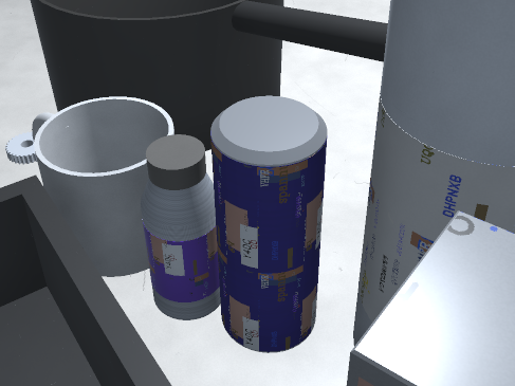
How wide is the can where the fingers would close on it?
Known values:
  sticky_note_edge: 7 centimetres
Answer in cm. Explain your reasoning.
Depth: about 32.1 cm
Opposite edges: (216, 224), (320, 224)
Span in the image = 320 - 216 = 104 px
Focal length: about 670 px
True span = depth * span in the image / focal length = 32.1 * 104 / 670 = 5.0 cm
